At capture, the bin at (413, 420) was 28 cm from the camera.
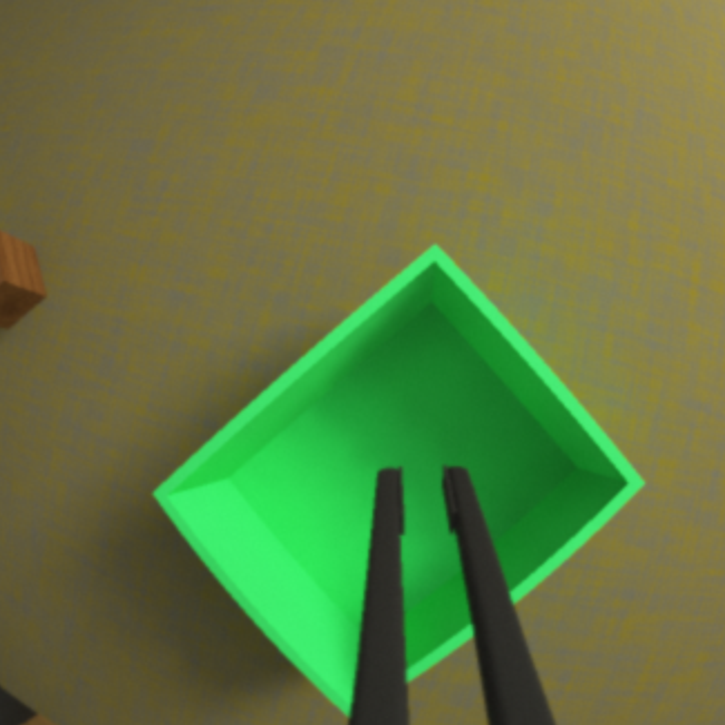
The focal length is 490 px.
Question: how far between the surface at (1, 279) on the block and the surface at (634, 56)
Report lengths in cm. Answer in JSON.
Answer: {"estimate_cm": 50.2}

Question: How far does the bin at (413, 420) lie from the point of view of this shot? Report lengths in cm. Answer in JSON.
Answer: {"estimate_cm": 28}

